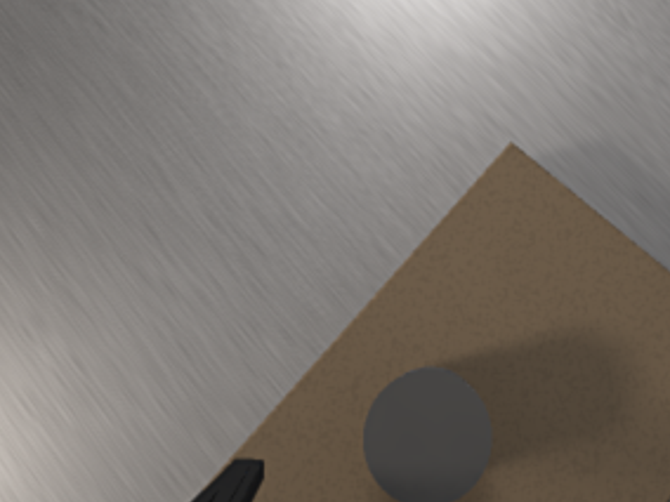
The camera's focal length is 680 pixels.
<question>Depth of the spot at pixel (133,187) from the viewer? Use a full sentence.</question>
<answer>Relative to the camera, the spot at pixel (133,187) sits at a depth of 235 millimetres.</answer>
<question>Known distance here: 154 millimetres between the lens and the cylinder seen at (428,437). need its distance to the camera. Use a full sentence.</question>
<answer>Relative to the camera, the cylinder seen at (428,437) sits at a depth of 154 millimetres.</answer>
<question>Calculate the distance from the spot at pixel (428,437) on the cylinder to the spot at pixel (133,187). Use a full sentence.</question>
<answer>Going straight from the spot at pixel (428,437) on the cylinder to the spot at pixel (133,187) covers 132 millimetres.</answer>
